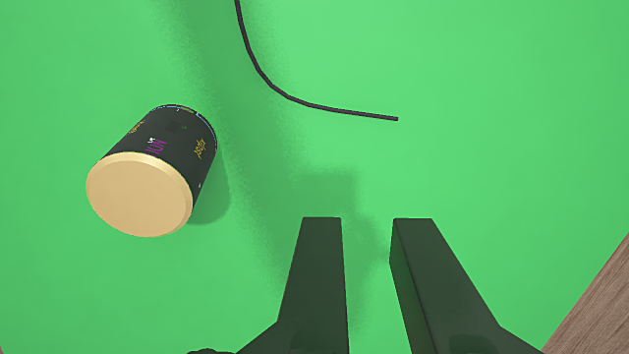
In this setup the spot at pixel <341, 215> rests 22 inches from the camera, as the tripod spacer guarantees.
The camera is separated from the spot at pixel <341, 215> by 22 inches.
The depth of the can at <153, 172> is 13 inches.
